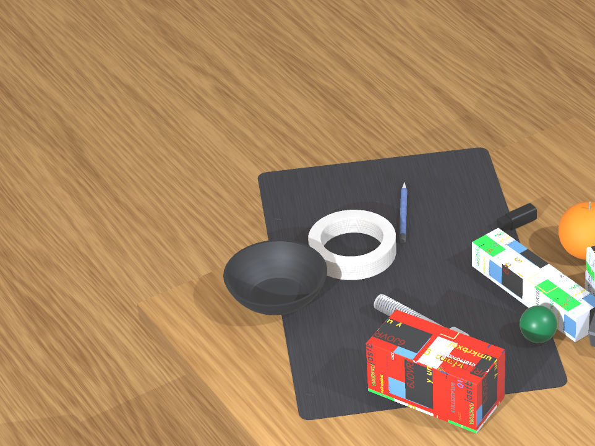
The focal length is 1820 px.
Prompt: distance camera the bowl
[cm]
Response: ~217 cm

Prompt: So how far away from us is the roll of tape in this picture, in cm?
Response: ~224 cm

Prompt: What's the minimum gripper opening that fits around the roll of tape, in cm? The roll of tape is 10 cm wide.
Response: 10 cm

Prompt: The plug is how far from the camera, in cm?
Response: ~218 cm

